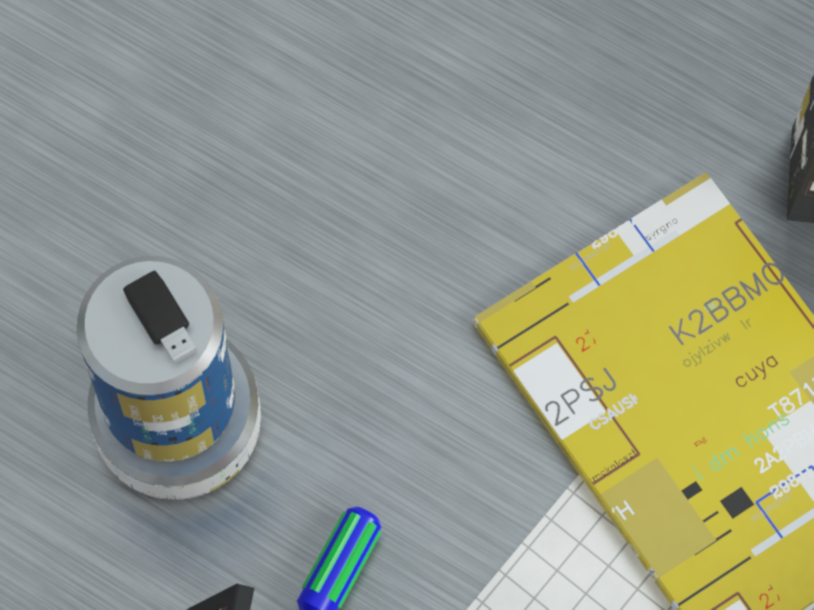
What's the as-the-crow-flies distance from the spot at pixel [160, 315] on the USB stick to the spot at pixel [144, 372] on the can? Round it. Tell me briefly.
About 0.03 m apart.
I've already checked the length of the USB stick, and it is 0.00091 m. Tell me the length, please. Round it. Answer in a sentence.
That 0.00091 m doesn't fit this picture. I'd estimate 0.04 m.
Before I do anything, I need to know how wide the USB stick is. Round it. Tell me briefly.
Somewhere near 0.02 m.
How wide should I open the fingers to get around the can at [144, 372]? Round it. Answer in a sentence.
I'd estimate 0.06 m.
